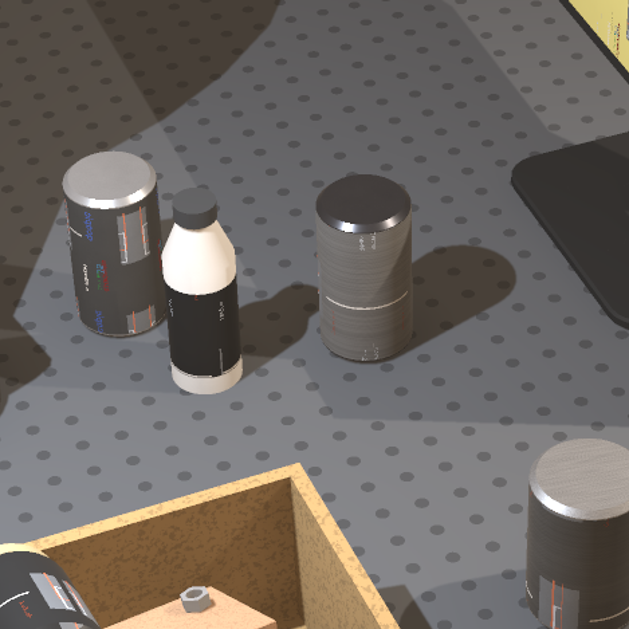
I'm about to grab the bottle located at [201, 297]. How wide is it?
About 5 cm.
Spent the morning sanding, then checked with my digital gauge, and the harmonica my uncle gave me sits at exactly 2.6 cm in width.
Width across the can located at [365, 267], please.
About 6 cm.
